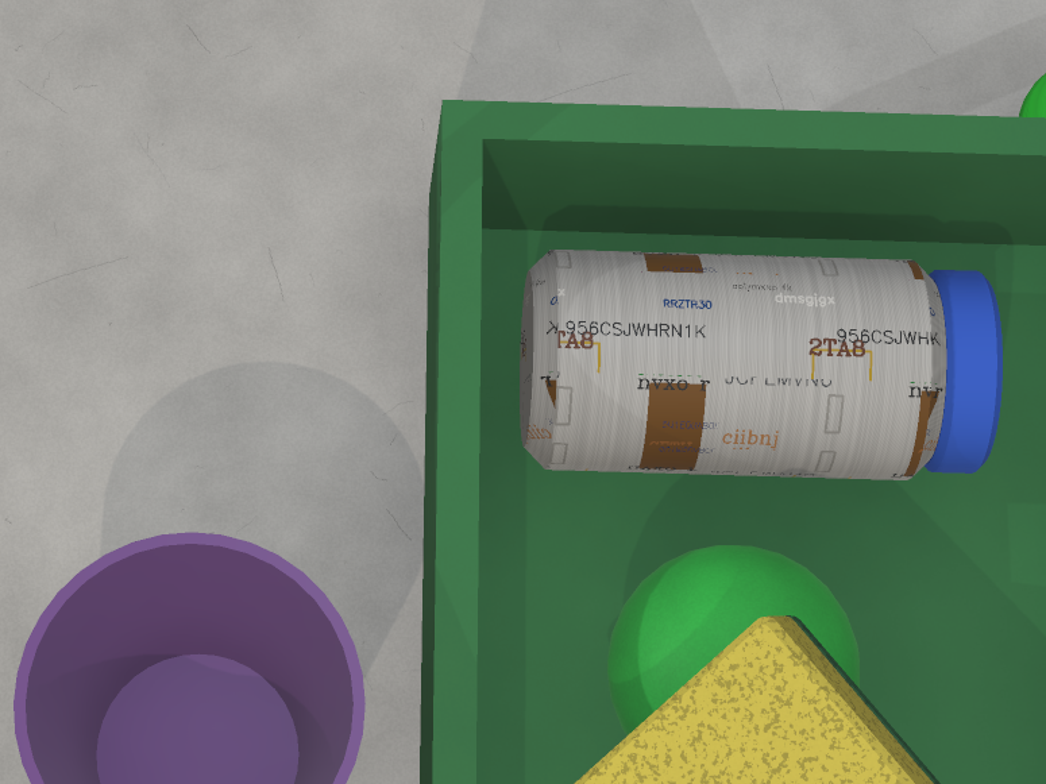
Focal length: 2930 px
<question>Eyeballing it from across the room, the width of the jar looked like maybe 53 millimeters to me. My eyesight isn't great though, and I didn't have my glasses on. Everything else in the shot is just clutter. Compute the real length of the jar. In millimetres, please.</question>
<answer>129 mm.</answer>
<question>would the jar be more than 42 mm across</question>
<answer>Yes.</answer>
